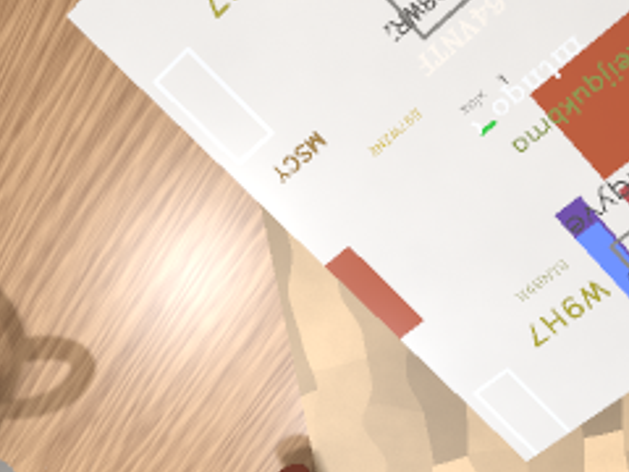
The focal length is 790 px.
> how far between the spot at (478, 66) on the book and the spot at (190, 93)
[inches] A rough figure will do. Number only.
4
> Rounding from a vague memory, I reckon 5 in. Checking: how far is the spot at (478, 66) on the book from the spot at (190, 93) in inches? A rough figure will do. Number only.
4
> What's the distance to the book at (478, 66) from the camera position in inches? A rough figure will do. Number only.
10
